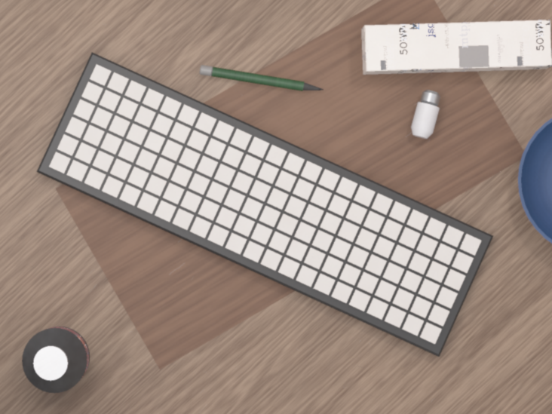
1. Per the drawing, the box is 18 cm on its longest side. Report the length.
18 cm.
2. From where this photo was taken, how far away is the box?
Roughly 237 cm.
